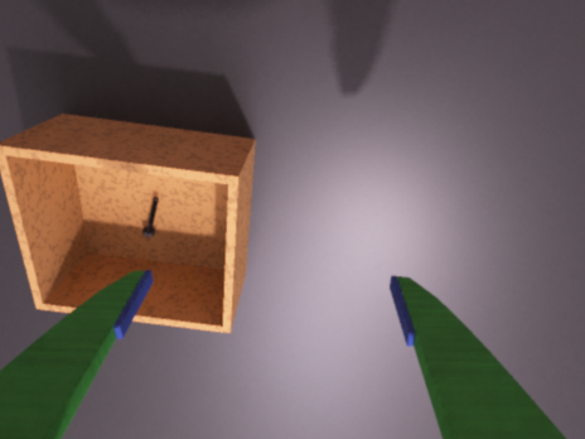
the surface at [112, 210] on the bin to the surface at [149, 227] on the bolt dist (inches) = 0.9
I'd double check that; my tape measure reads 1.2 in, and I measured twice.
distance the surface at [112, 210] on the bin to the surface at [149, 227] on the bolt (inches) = 1.2
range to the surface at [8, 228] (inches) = 12.6
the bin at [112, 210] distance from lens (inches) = 11.8
